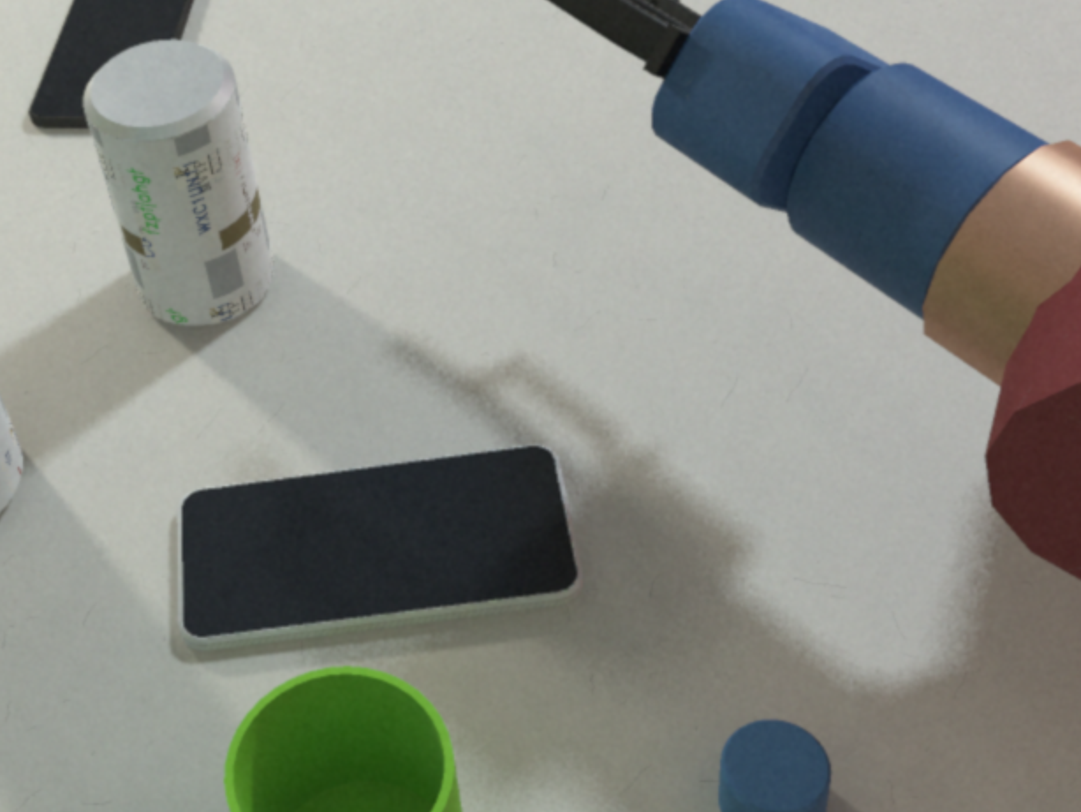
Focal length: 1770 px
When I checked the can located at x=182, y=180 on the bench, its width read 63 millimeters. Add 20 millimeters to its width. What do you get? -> 83 millimeters
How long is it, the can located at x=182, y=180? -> 133 millimeters
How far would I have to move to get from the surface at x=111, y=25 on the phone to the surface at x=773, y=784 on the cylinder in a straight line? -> 566 millimeters
